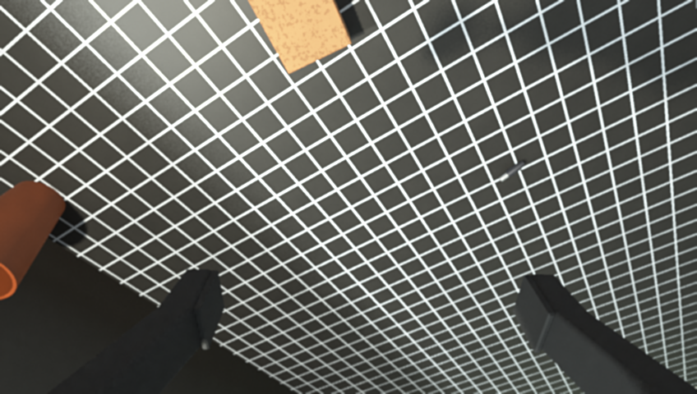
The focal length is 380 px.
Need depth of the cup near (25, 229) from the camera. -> 377 mm
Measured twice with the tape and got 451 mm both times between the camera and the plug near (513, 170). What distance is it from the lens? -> 451 mm
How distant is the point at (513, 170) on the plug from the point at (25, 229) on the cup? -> 526 mm
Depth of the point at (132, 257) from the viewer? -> 503 mm
